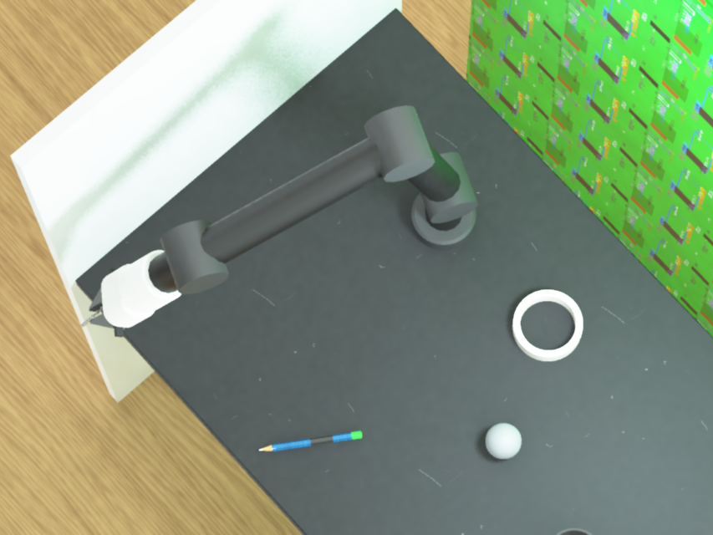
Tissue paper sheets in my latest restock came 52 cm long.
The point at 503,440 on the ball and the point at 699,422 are 27 cm apart.
